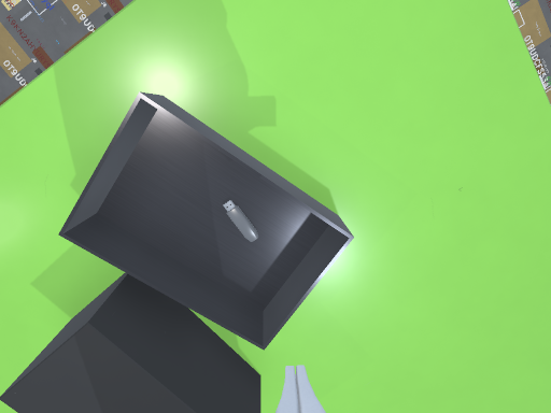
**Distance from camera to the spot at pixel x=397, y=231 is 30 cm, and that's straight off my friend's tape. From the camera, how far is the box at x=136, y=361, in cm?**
around 22.2 cm

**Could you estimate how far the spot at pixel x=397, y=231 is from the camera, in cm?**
30 cm

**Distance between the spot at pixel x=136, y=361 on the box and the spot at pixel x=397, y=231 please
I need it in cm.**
around 22.8 cm

